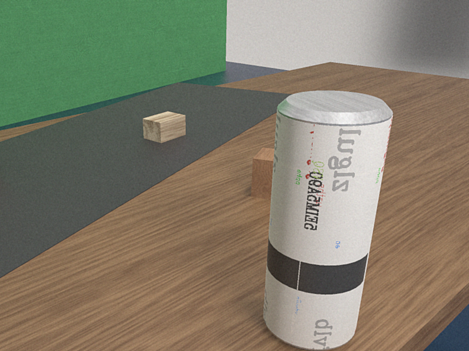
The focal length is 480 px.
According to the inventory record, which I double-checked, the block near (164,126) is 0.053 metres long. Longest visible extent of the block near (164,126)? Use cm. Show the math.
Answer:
Actual size ≈ 5.3 cm (from the question)
Answer: 5.3 cm
